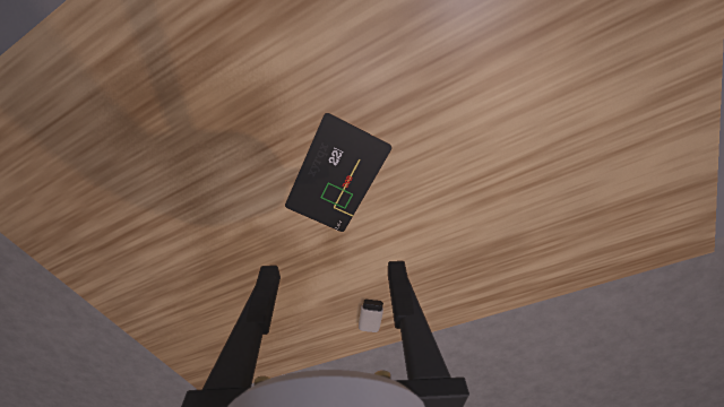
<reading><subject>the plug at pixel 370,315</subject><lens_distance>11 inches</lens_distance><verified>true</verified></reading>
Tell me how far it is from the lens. The plug at pixel 370,315 has a depth from the camera of 11 inches.
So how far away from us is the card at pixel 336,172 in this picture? Seen from the camera, the card at pixel 336,172 lies at a depth of 9 inches.
